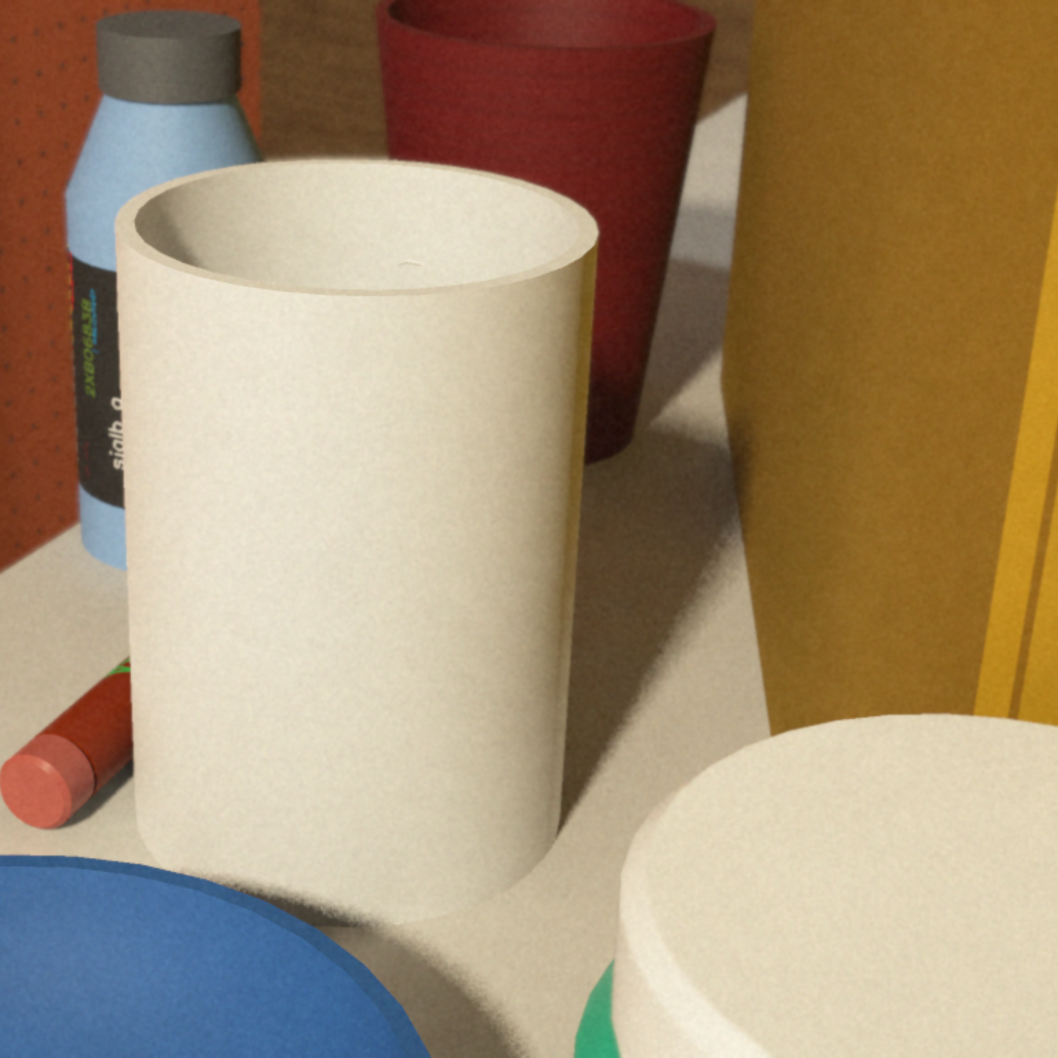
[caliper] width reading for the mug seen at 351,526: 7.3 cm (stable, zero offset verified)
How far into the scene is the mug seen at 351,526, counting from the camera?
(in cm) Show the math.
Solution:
Physical size: about 7.3 cm (as stated)
Edge pixels: (127, 542), (577, 542)
Size in pixels = 577 - 127 = 450 px
Focal length: about 2060 px
Depth = focal length * physical size / size in pixels = 2060 * 7.3 / 450 = 33.4 cm
